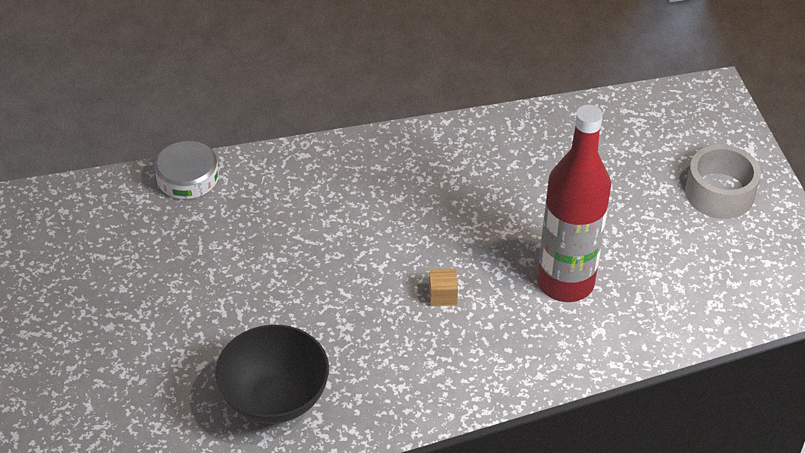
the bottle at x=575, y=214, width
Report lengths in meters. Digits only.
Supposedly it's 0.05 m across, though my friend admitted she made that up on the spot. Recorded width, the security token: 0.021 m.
0.07
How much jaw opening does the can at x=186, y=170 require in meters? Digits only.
0.08
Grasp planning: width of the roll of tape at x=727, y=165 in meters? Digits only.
0.09
